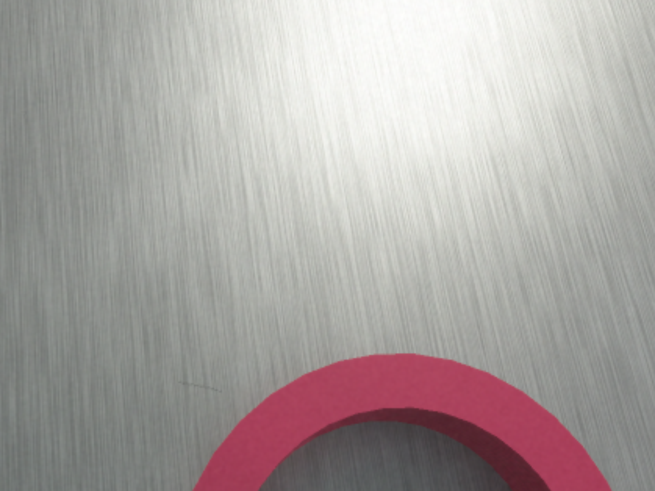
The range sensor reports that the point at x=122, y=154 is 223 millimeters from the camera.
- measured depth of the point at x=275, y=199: 224 millimeters.
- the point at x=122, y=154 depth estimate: 223 millimeters.
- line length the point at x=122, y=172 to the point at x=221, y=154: 27 millimeters.
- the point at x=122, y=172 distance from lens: 221 millimeters.
